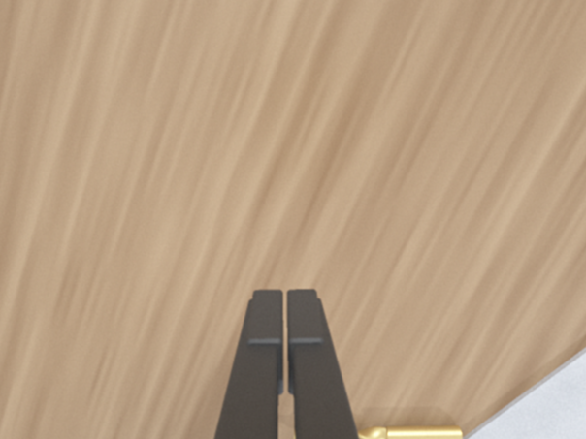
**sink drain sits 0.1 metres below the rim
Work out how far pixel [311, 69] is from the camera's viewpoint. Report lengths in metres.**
0.147 metres

